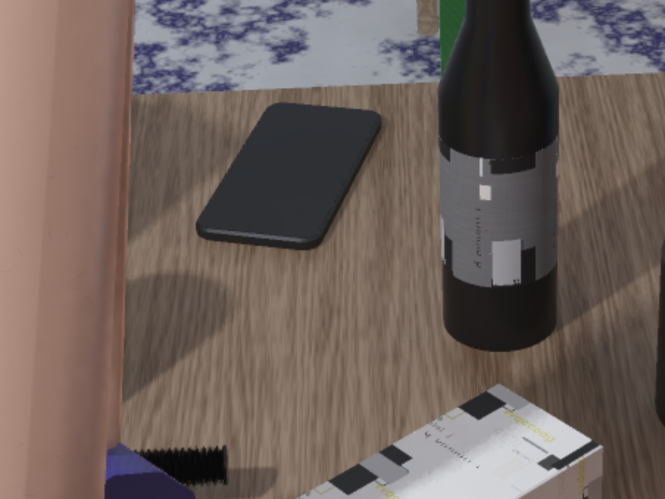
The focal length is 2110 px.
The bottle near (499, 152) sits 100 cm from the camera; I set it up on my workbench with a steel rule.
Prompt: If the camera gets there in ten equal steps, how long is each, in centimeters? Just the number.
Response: 10

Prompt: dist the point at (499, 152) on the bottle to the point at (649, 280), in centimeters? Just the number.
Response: 15.4

